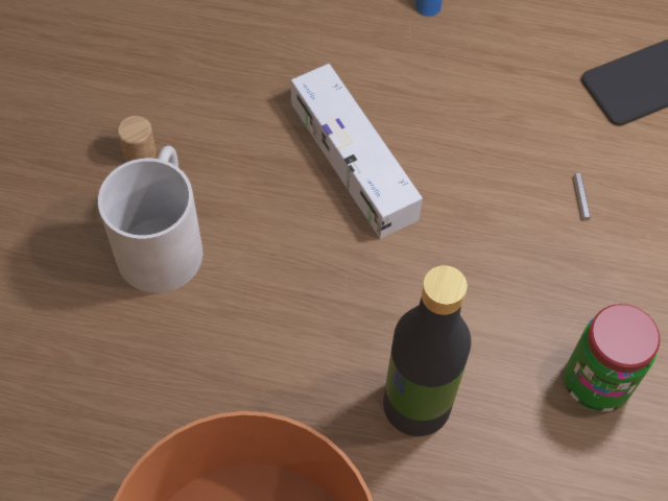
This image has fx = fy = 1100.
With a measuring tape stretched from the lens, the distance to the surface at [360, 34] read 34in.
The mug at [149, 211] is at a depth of 30.2in.
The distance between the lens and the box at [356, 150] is 30.5in.
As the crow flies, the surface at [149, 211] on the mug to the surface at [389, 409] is 8.6in.
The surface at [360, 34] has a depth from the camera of 34in.
